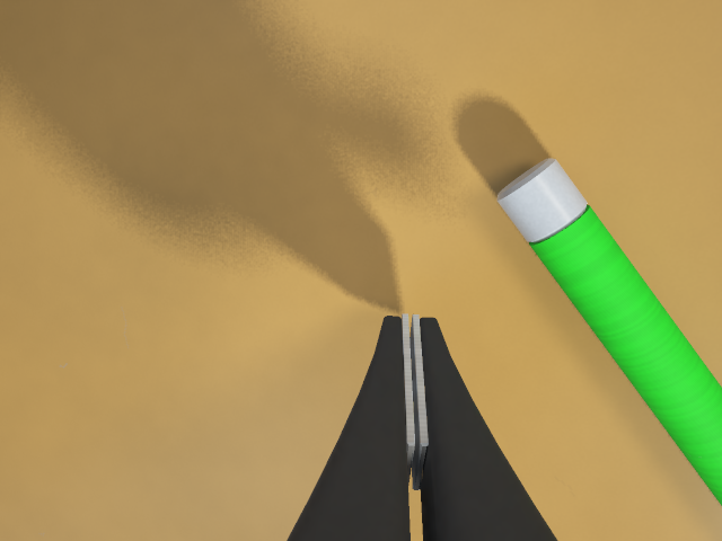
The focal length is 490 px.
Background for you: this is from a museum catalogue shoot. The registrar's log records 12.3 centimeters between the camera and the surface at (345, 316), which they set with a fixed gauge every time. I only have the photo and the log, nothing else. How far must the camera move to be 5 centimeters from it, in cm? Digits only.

7.3

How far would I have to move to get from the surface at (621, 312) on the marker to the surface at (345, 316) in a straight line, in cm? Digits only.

6.1

